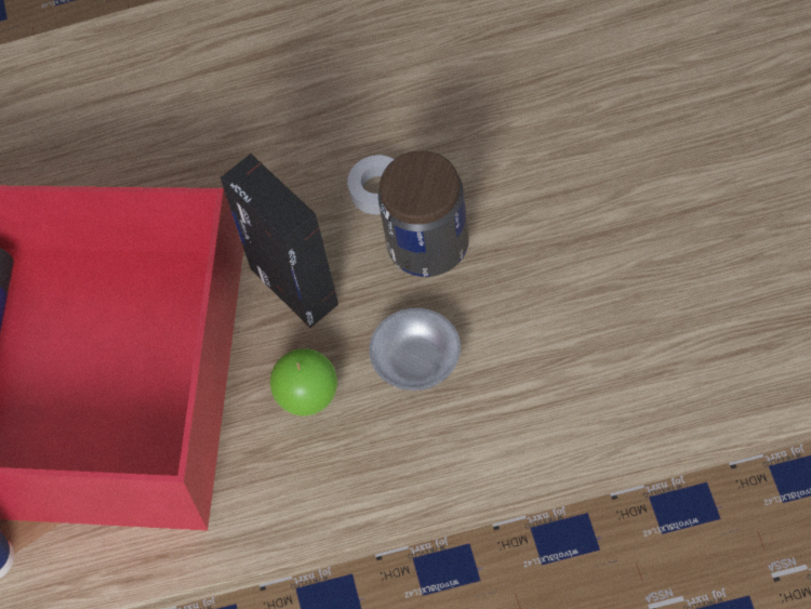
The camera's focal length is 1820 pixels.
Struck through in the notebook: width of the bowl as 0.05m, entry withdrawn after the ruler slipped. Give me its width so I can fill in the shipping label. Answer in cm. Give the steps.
Distance from the camera ≈ 173.4 cm
Edges: (369, 349), (460, 349)
Apparent size = 460 - 369 = 91 px
True size = distance from the camera * apparent size / focal length = 173.4 * 91 / 1820 = 8.7 cm
